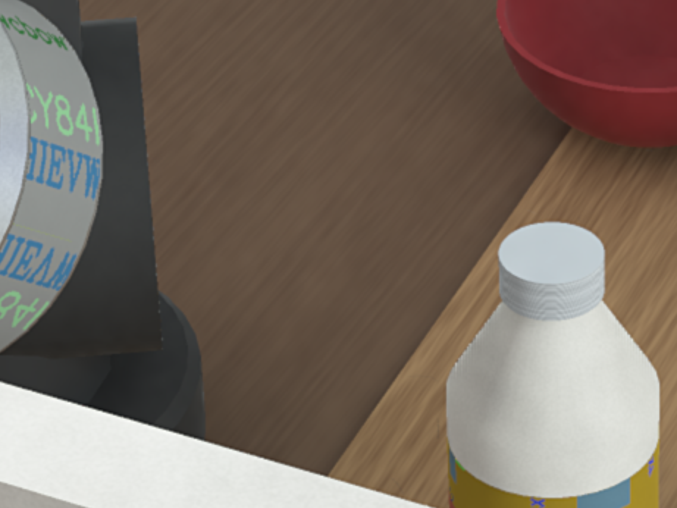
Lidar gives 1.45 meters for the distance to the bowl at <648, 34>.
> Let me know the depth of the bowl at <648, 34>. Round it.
1.45 meters
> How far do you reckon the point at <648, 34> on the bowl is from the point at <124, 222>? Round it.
0.33 meters
